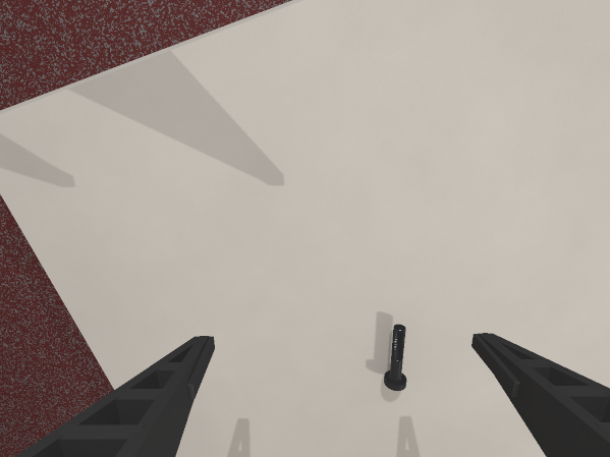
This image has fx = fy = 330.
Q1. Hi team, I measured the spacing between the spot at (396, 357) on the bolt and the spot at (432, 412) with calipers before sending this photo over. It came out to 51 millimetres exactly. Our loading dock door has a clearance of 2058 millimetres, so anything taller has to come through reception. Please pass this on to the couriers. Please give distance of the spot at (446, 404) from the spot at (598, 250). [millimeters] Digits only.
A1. 110

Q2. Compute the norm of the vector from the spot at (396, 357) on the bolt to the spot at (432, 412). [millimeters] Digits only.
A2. 51

